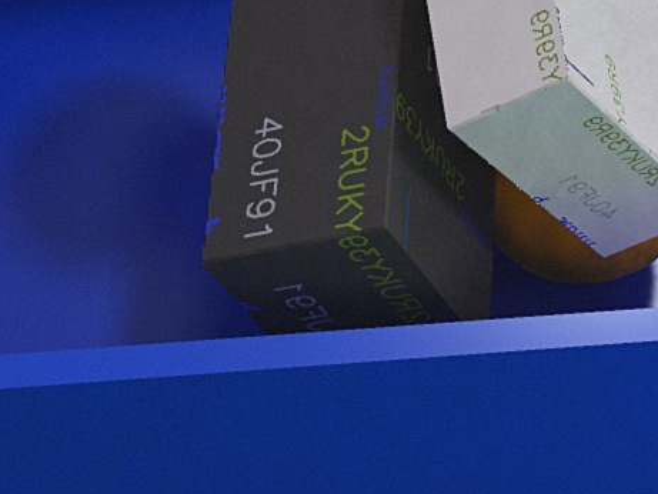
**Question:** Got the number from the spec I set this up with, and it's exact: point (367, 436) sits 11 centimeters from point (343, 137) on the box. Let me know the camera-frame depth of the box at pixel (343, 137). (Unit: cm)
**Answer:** Around 94.7 cm.

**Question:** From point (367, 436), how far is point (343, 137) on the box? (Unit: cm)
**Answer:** 11 cm.

